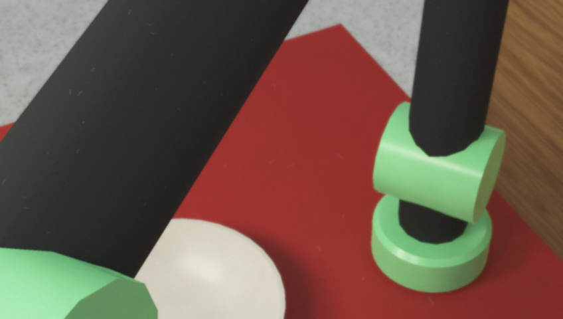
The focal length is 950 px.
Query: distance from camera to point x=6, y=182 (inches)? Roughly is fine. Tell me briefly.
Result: Roughly 9 inches from the viewpoint.
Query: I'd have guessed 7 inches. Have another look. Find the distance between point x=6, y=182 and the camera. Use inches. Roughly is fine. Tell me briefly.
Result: 9 inches.
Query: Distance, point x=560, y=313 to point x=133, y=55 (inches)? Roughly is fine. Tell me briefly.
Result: 19 inches or so.
